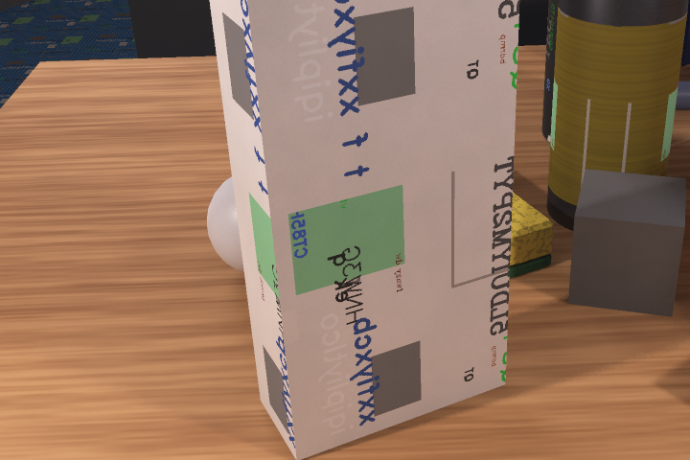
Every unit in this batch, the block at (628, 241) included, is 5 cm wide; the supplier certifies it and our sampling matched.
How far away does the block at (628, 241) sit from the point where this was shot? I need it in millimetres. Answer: 451mm.
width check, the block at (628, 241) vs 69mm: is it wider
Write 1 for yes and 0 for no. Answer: 0
